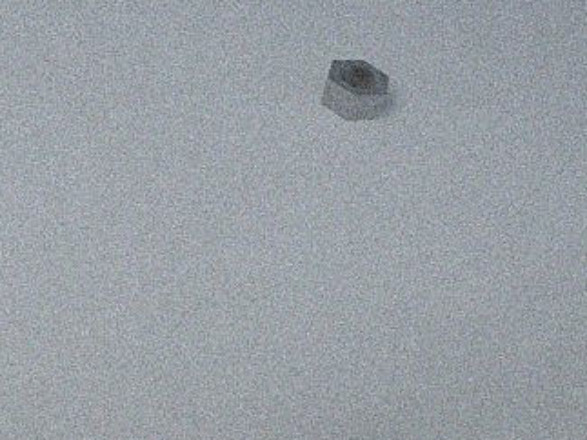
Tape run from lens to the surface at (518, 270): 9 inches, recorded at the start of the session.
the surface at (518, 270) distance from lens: 9 inches.
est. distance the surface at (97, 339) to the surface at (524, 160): 5.7 inches.
